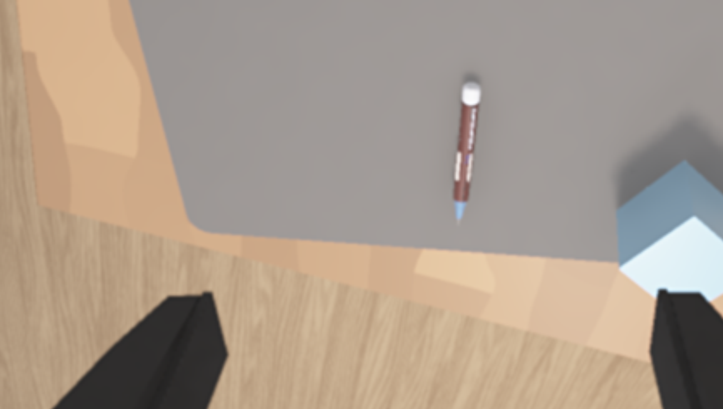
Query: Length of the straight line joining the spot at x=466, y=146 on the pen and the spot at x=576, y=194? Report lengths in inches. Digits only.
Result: 2.9
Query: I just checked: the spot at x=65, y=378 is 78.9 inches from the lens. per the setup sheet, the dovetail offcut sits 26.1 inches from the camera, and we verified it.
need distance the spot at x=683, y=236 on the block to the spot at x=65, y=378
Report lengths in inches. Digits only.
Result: 72.6
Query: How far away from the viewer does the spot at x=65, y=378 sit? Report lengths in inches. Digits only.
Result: 78.9
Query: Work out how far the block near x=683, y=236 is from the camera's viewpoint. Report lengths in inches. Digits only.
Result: 15.9
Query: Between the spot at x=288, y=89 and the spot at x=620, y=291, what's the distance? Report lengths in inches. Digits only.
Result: 9.6
